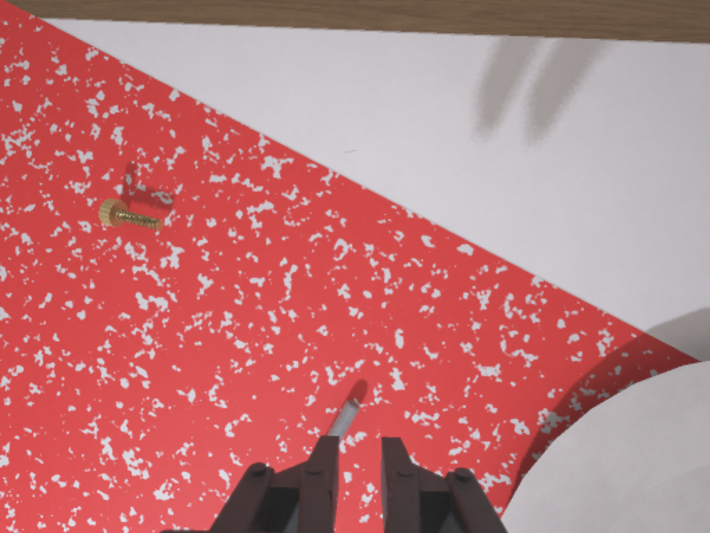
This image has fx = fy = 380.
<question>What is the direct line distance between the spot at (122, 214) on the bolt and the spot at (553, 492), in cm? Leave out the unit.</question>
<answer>25.7</answer>
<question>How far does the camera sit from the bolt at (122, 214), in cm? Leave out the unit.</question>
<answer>19.8</answer>
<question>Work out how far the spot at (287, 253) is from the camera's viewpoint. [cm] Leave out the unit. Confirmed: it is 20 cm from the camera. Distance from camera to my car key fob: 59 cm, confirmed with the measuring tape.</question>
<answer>20</answer>
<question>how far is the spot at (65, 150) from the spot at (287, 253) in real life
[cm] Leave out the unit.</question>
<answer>13.5</answer>
